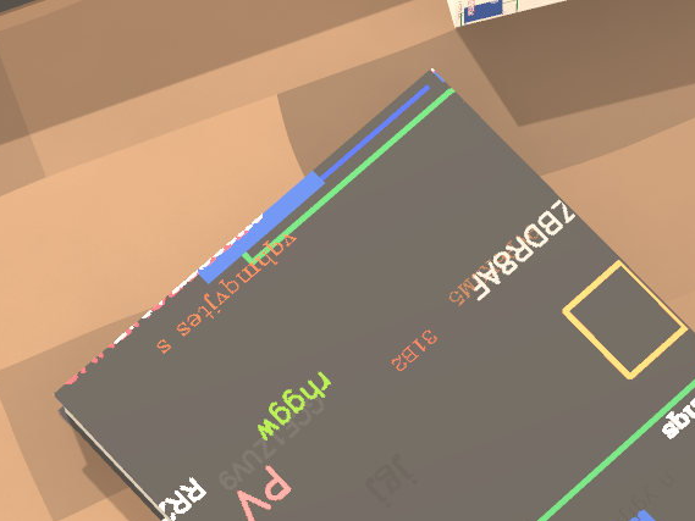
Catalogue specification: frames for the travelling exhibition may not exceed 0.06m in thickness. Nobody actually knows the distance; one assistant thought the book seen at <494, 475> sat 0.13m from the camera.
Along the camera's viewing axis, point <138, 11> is 1.46m out.
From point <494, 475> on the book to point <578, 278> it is 0.07m.
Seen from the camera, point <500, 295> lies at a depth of 1.41m.
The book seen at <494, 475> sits 1.39m from the camera.
